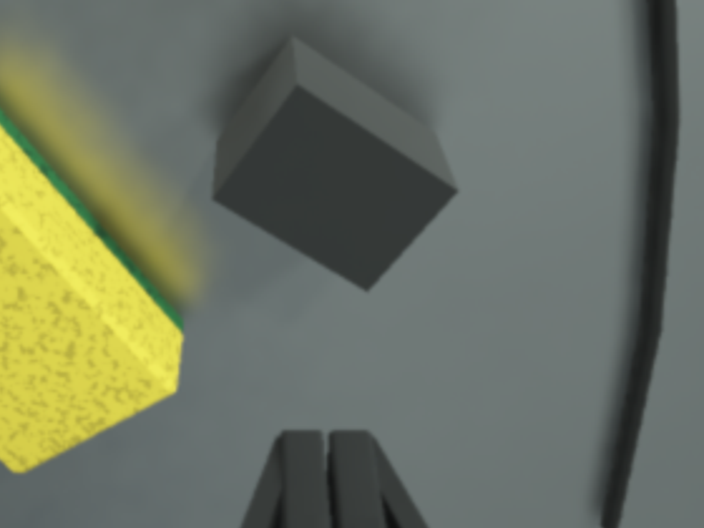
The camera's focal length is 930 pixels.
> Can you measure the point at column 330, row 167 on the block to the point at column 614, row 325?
Approximately 4.8 inches
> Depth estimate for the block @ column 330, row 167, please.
Approximately 8.7 inches
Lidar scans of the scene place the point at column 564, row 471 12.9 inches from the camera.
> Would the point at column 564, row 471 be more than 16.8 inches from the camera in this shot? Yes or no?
No
